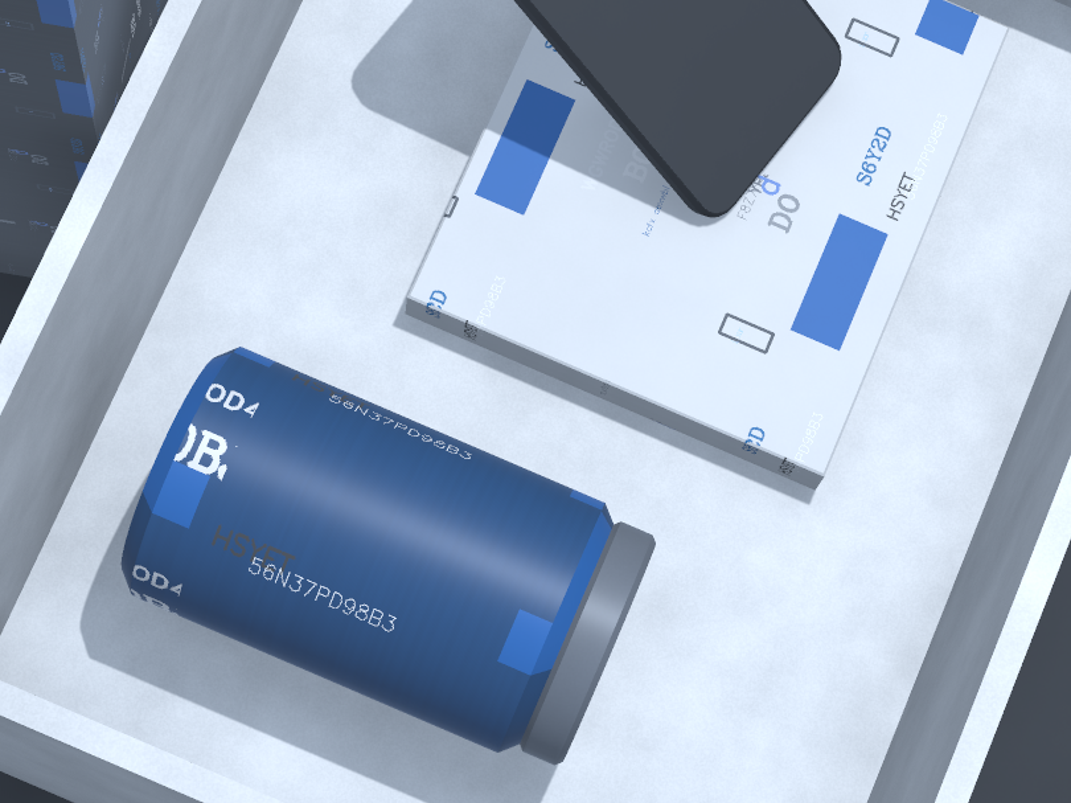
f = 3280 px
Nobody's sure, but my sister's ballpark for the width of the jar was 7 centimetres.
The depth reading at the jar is 100 centimetres.
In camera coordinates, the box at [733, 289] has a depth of 110 centimetres.
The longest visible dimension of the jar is 15 centimetres.
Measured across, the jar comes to 8 centimetres.
